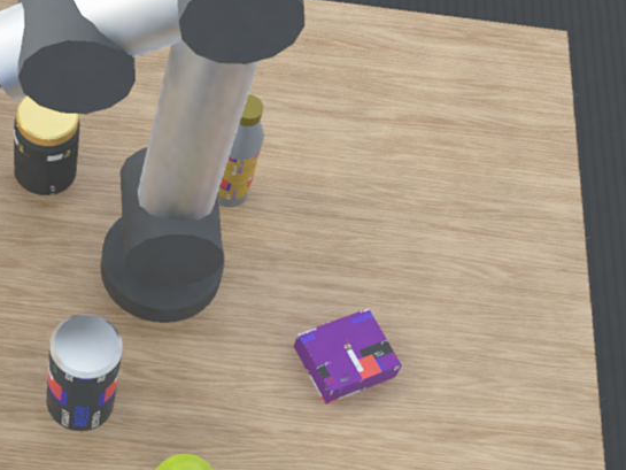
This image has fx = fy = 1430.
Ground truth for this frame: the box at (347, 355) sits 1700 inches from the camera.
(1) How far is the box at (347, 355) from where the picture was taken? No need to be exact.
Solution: Roughly 56 inches. The 1700 inches figure must have the wrong number or unit.
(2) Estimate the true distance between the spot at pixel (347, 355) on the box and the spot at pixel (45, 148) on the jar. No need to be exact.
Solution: Straight line: 14 inches.
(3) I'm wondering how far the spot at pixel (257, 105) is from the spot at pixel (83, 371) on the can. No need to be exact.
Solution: I get 13 inches.
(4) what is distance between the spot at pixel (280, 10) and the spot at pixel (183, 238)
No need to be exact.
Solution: Close to 12 inches.
